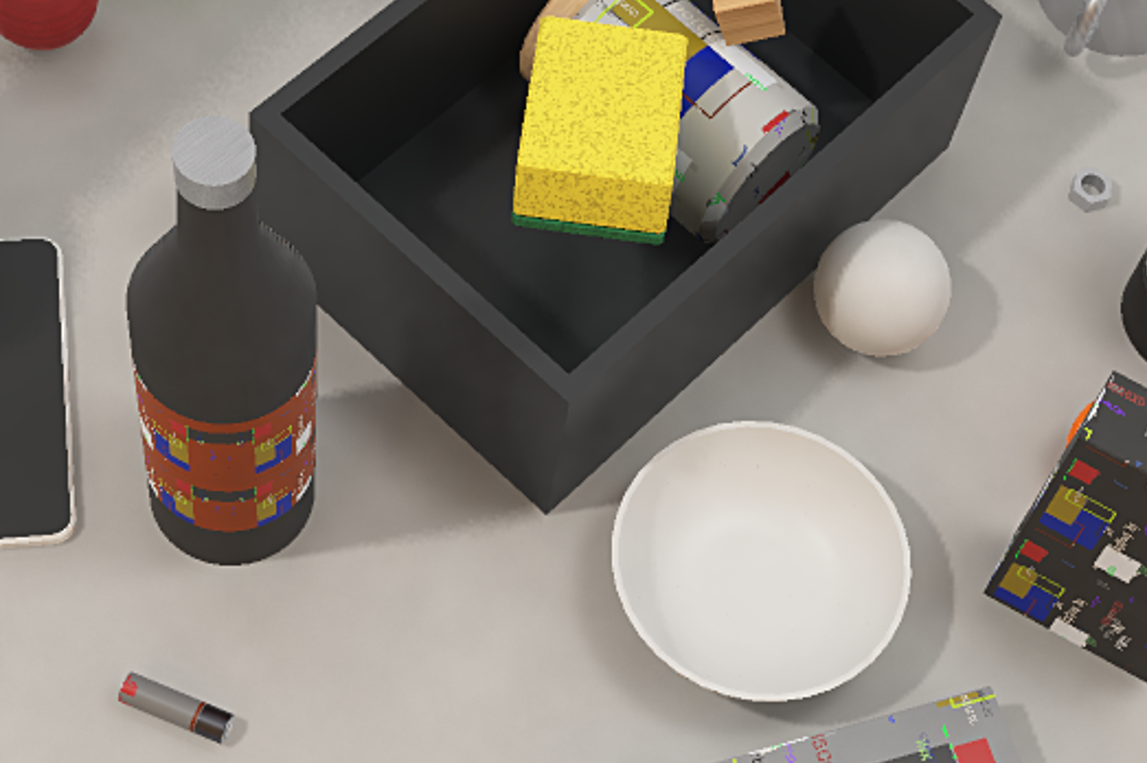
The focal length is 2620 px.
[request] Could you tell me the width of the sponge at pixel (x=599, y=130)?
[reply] approx. 6.8 cm
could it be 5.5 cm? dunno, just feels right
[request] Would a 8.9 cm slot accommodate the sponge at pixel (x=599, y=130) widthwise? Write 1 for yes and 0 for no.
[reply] 1
